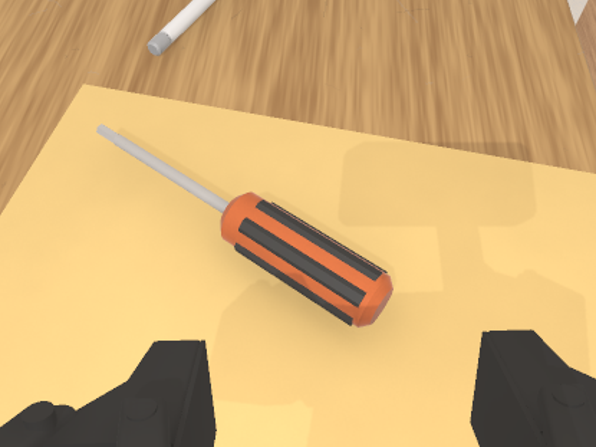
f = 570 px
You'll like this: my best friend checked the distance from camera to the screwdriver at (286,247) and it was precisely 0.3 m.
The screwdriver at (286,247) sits 0.3 m from the camera.
